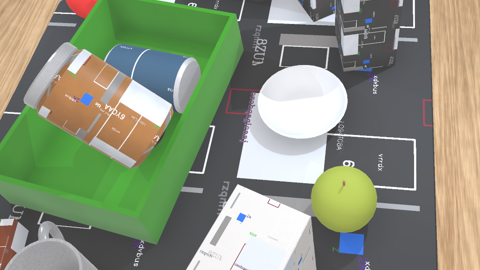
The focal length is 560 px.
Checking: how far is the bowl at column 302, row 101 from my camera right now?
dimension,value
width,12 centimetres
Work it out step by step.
Actual size = 12.0 cm (as stated)
Opposite edges: (258, 101), (347, 101)
Size in the image = 347 − 258 = 89 px
Distance = focal length × actual size / size in the image = 560 × 12.0 / 89 = 75.5 cm
